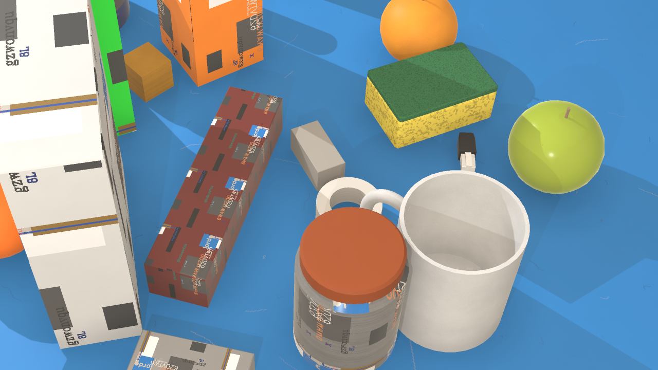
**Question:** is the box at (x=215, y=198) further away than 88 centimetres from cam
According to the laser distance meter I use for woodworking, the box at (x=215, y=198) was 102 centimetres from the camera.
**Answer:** yes

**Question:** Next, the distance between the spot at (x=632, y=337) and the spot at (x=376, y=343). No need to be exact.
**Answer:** about 29 centimetres

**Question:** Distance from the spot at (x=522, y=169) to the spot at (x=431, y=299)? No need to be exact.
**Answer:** about 24 centimetres

